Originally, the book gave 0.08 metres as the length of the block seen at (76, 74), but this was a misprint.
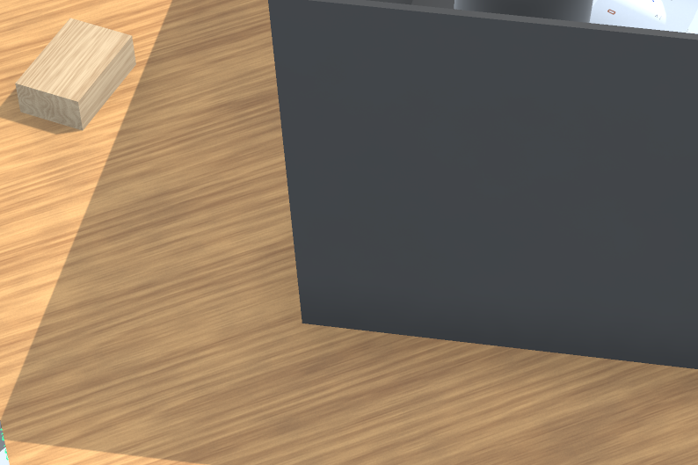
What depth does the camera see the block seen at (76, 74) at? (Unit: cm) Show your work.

Real span ≈ 6.5 cm
Opposite edges: (40, 117), (111, 30)
Apparent span = √((111 − 40)² + (117 − 30)²) = 112 px
Focal length ≈ 3100 px
Distance = focal length × real span / apparent span = 3100 × 6.5 / 112 = 179.9 cm
